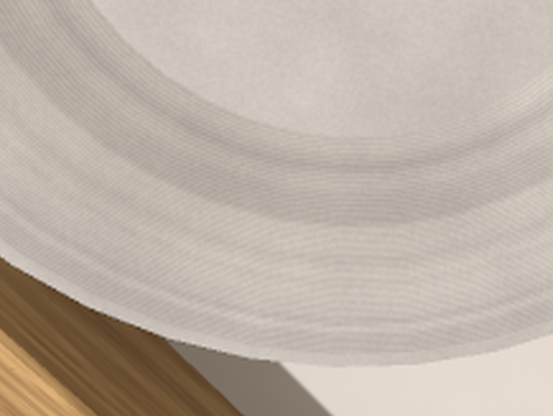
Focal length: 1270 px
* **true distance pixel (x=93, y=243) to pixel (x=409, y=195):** 5.7 cm
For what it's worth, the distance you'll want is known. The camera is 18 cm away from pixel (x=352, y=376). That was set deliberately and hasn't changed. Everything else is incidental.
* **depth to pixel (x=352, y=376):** 18 cm
